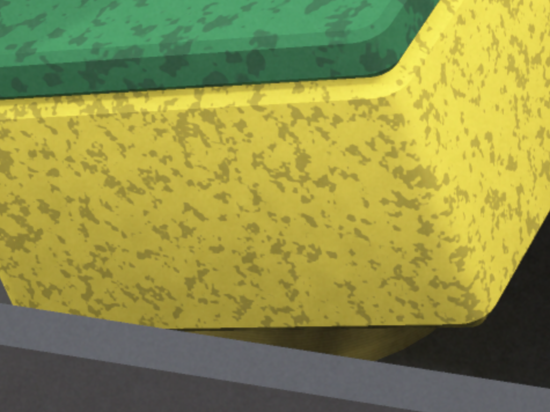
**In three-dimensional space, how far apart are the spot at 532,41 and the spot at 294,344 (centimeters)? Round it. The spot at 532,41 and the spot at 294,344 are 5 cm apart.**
5

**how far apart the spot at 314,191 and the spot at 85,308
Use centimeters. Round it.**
3

